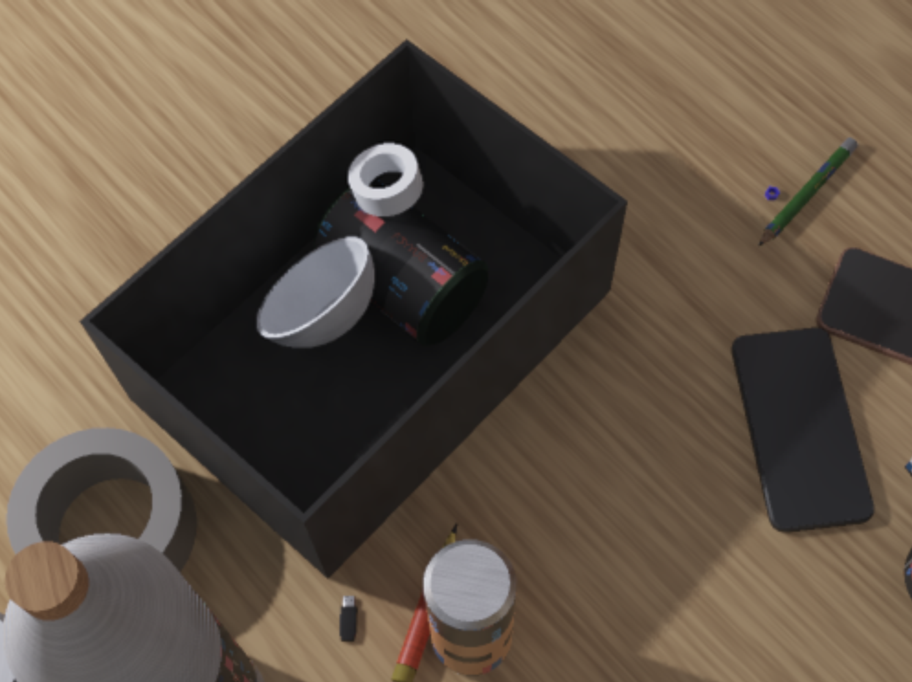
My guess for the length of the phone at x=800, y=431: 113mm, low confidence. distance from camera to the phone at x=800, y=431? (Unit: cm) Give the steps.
Real size ≈ 14.9 cm
Endpoints: (780, 332), (825, 527)
Size in pixels = √((825 − 780)² + (527 − 332)²) = 200 px
Focal length ≈ 1220 px
Distance from the camera = focal length × real size / size in pixels = 1220 × 14.9 / 200 = 90.9 cm
